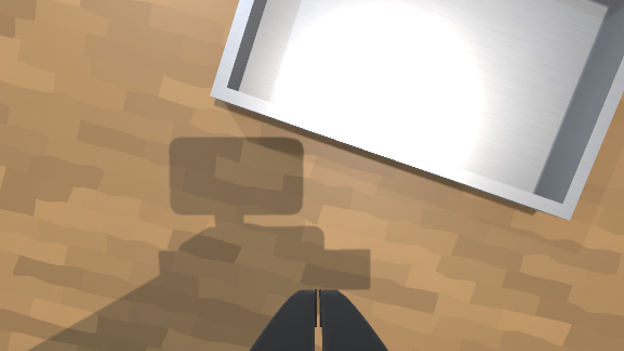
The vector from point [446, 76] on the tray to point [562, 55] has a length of 2.6 inches.
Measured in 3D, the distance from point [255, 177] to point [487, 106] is 5.4 inches.
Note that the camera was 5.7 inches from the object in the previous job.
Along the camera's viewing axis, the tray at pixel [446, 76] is 8.6 inches out.
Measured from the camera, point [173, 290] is 9.2 inches away.
